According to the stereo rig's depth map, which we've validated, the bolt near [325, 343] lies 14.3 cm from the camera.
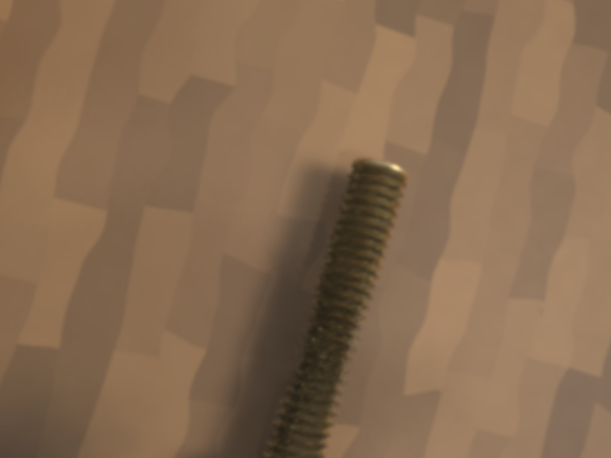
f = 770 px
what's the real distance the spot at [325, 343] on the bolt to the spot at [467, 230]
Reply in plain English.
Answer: Straight line: 4.5 cm.
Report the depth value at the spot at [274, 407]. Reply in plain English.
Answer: Depth: 15.4 cm.
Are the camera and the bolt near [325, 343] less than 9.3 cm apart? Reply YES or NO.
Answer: NO
